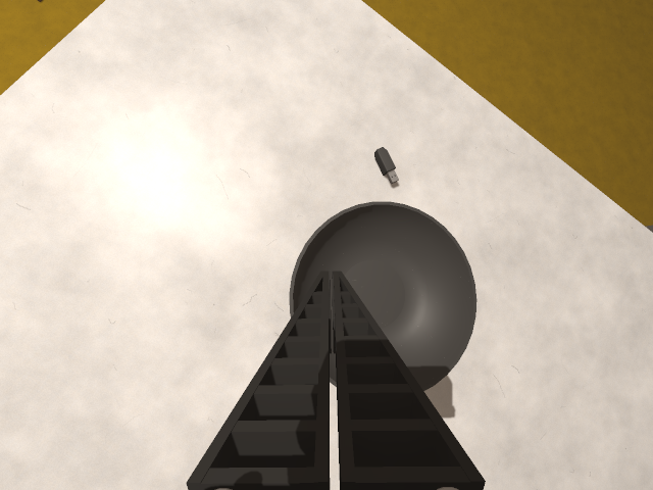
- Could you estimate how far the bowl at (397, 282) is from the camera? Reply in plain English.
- Seen from the camera, the bowl at (397, 282) lies at a depth of 28.4cm.
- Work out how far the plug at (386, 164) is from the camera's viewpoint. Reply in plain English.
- The range from the camera to the plug at (386, 164) is 28.6cm.
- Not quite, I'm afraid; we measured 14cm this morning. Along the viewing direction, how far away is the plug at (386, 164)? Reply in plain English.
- The distance from the camera to the plug at (386, 164) is 14cm.
